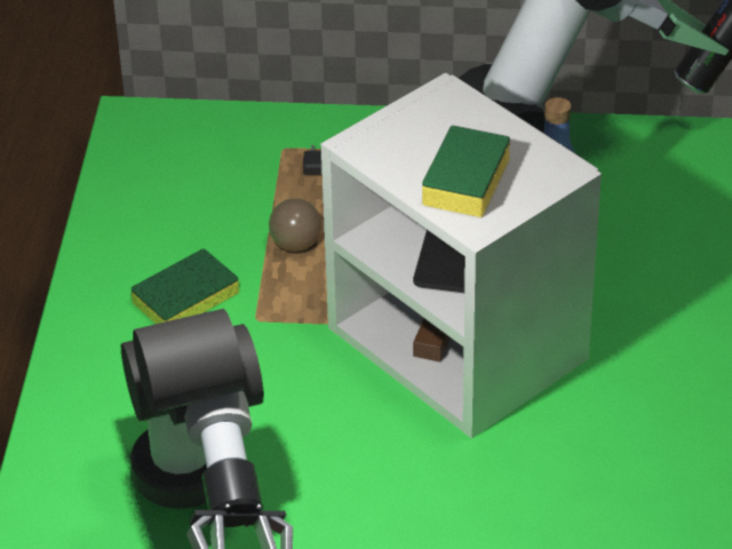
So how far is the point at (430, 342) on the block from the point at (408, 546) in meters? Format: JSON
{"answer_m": 0.28}

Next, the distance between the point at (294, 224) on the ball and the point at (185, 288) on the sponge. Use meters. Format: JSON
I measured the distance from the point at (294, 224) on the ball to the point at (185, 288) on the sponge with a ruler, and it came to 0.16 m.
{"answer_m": 0.16}

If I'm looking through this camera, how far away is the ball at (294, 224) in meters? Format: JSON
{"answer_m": 2.84}

